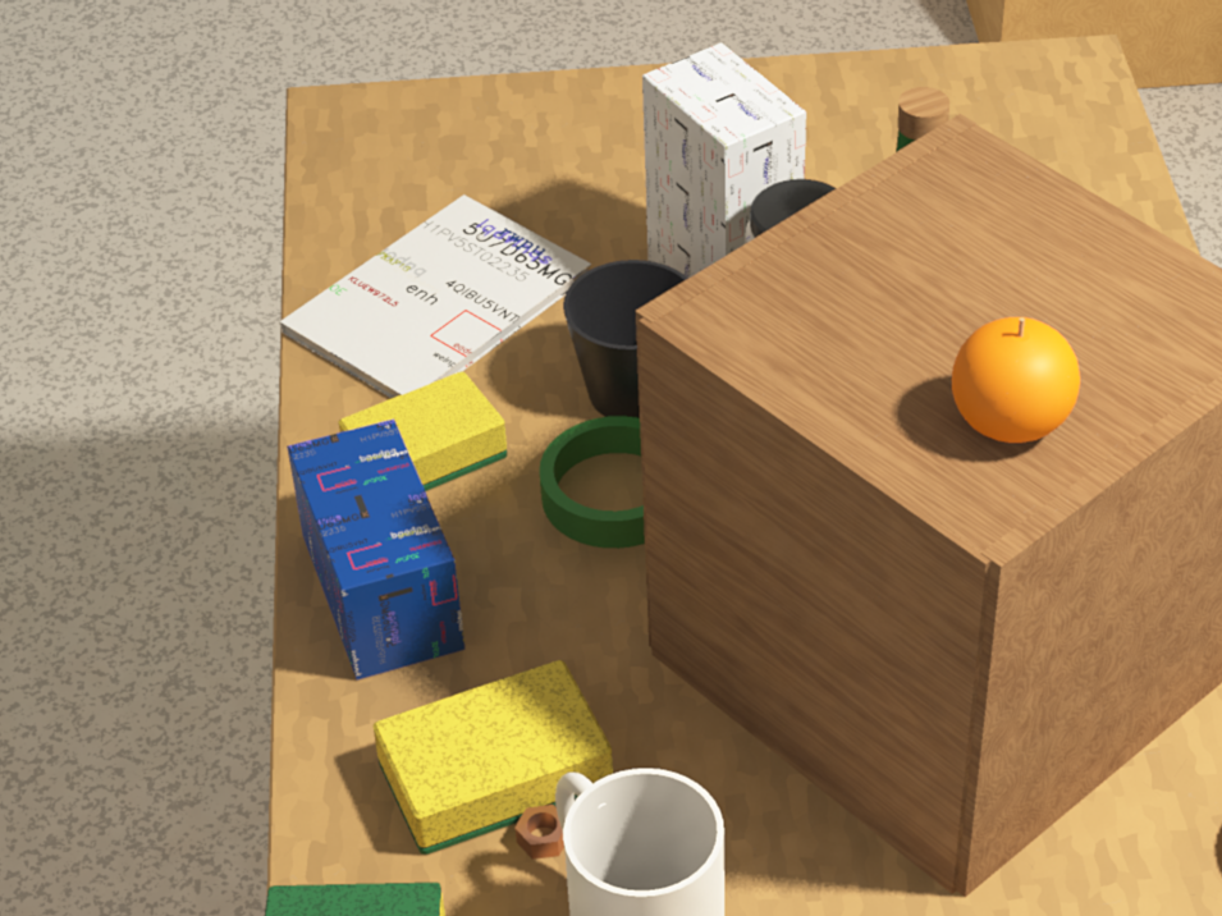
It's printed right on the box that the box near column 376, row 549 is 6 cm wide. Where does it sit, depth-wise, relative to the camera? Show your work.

Physical span = 6.0 cm, as given
Edges: (316, 569), (438, 524)
Span in pixels = √((438 - 316)² + (569 - 524)²) = 130 px
Focal length ≈ 2490 px
Depth = focal length × physical span / span in pixels = 2490 × 6.0 / 130 = 114.9 cm
